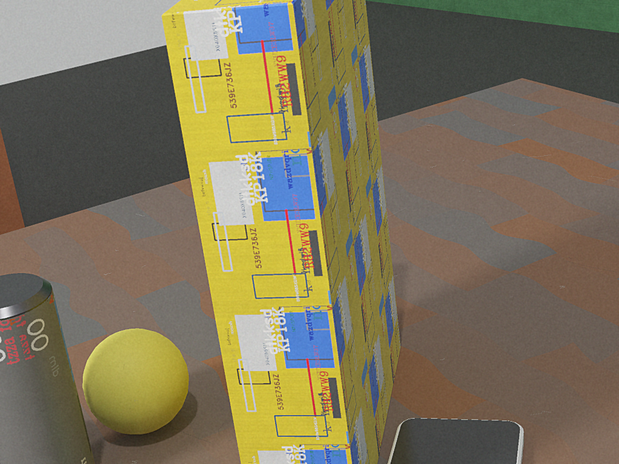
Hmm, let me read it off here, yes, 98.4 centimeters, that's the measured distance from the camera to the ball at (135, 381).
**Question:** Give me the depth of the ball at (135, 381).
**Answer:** 98.4 centimeters

